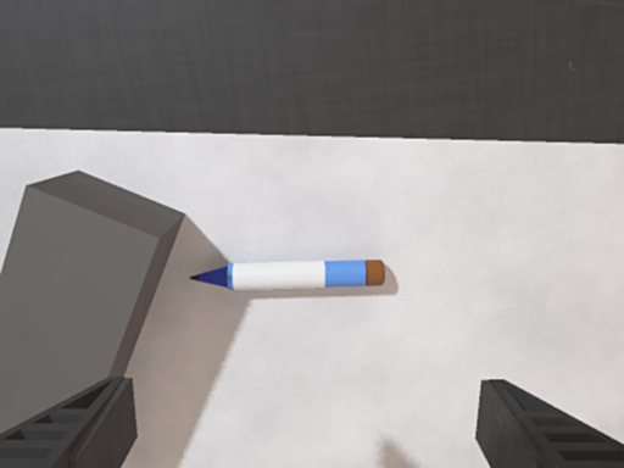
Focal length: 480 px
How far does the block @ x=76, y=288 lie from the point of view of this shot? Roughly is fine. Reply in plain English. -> It's about 17 cm away.
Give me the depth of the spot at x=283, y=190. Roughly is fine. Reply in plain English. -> Approximately 21 cm.
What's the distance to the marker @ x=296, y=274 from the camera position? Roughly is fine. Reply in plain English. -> Approximately 20 cm.
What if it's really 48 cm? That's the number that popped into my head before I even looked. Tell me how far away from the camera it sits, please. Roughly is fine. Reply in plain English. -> Close to 20 cm.
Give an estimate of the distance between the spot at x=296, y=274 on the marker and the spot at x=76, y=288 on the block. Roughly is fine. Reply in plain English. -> Roughly 9 cm in a straight line.
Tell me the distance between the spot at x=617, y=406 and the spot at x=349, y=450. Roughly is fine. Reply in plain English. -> Looks like 14 cm.
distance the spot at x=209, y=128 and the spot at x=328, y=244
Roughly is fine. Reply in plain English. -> ~7 cm
